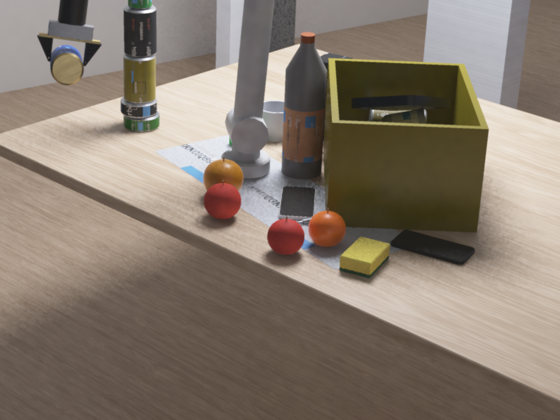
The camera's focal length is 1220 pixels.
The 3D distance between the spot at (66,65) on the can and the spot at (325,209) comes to 0.59 m.
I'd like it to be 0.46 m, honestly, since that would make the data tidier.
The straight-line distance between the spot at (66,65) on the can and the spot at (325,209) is 0.59 m.
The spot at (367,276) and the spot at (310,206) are 0.3 m apart.
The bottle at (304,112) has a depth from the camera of 2.56 m.
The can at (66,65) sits 2.43 m from the camera.
